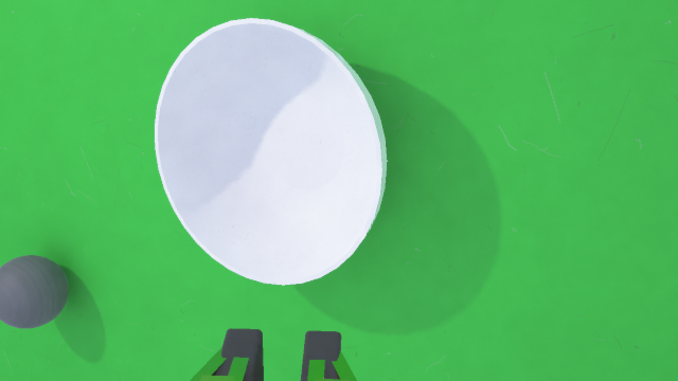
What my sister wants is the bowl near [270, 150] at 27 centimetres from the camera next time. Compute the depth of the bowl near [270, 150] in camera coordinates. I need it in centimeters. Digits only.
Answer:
48.6
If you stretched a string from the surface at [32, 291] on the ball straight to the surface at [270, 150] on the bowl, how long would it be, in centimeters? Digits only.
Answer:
27.5
